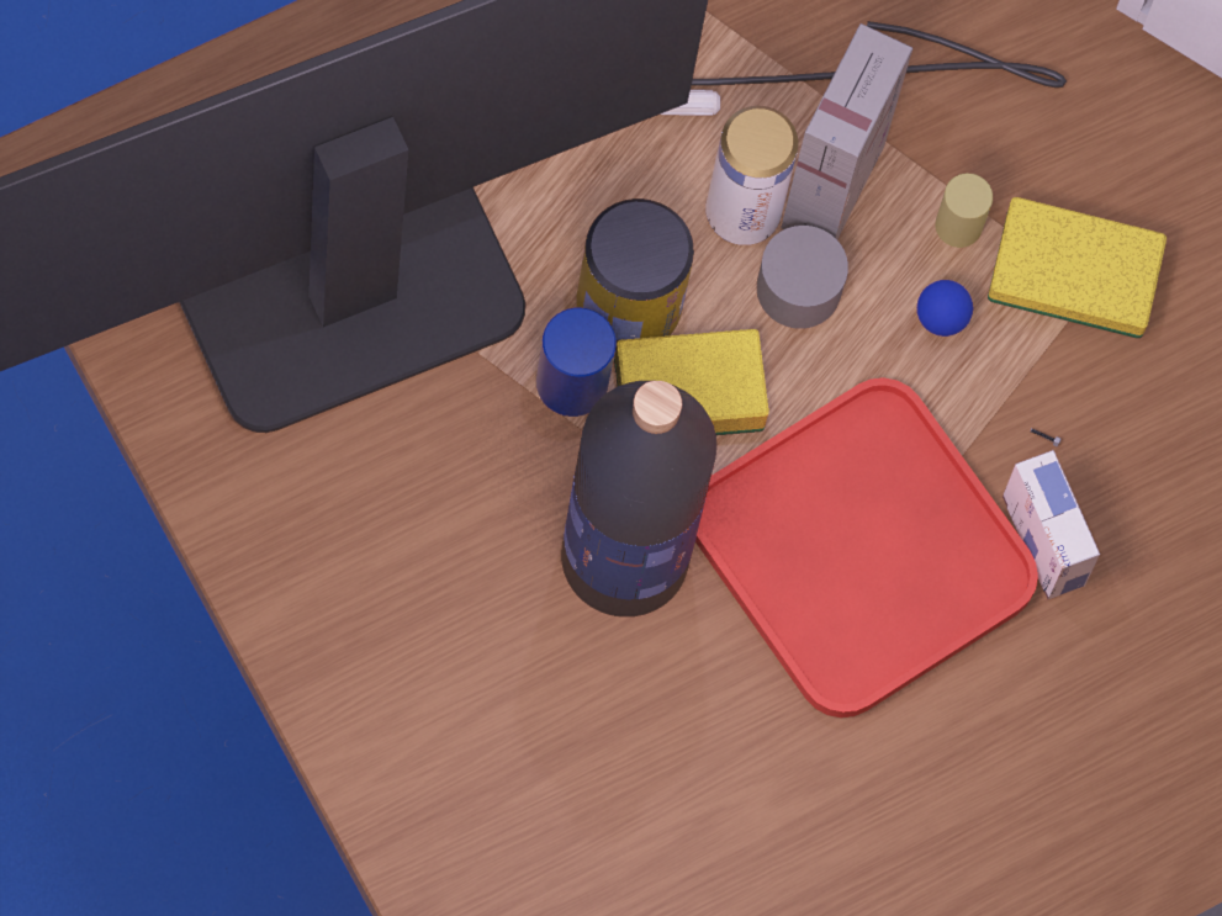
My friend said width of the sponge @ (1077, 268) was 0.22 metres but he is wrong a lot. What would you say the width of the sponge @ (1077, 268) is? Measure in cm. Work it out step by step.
Distance ≈ 391.3 cm
Opposite edges: (1064, 320), (1090, 216)
Span in the image = √((1090 - 1064)² + (320 - 216)²) = 107 px
Focal length ≈ 5600 px
Actual span = distance · span in the image / focal length = 391.3 · 107 / 5600 = 7.5 cm
